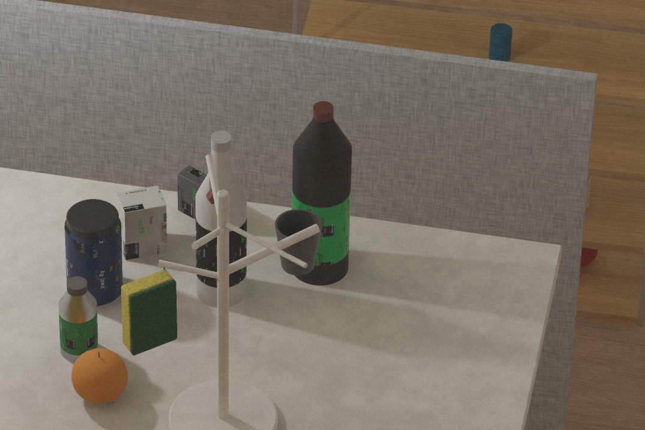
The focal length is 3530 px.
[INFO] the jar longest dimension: 0.5 feet
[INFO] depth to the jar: 17.2 feet
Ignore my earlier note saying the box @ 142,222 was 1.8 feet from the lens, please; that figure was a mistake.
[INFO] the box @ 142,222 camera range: 17.6 feet
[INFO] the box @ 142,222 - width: 0.2 feet
